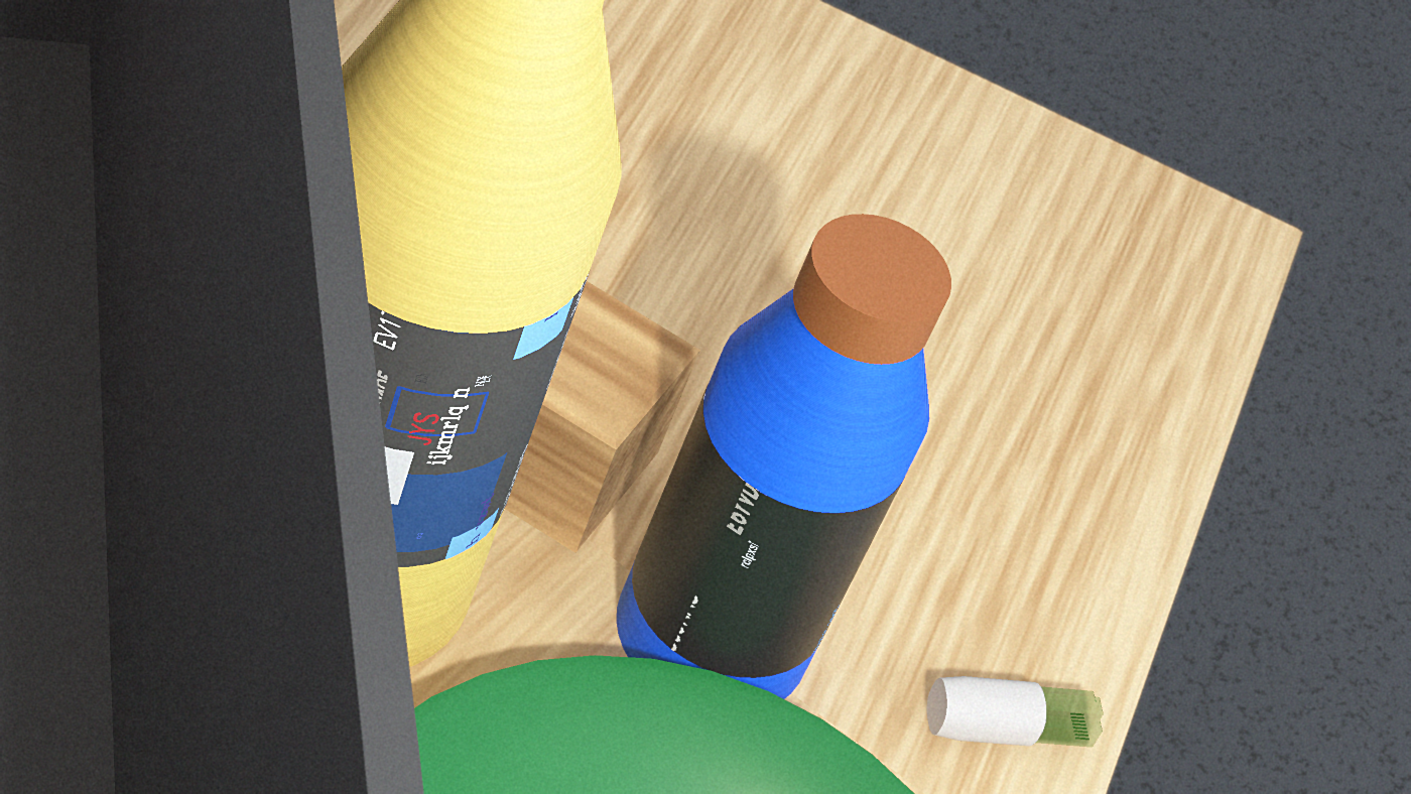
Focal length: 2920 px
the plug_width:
1.5 centimeters
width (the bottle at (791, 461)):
4.6 centimeters
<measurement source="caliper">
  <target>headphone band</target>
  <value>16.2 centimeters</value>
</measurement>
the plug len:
4.1 centimeters
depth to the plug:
67.7 centimeters
